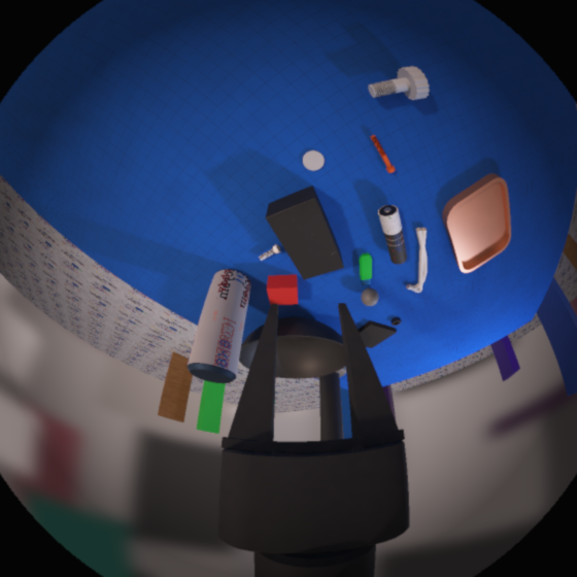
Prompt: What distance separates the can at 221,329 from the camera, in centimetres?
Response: 20.6 cm

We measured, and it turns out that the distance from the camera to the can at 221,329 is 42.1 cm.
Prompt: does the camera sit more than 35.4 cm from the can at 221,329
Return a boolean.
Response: true

